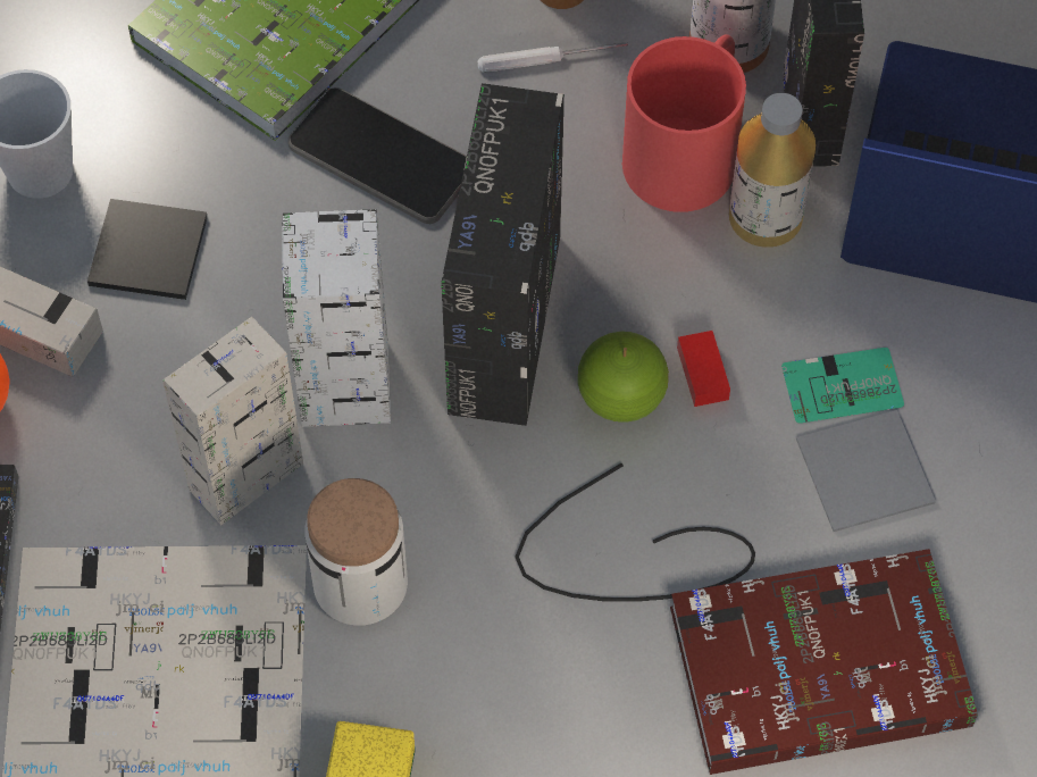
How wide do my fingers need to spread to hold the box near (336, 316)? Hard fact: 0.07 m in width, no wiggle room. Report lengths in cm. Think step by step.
Physical span = 7.0 cm (your figure)
There's nothing to calculate: the width is 7.0 cm.
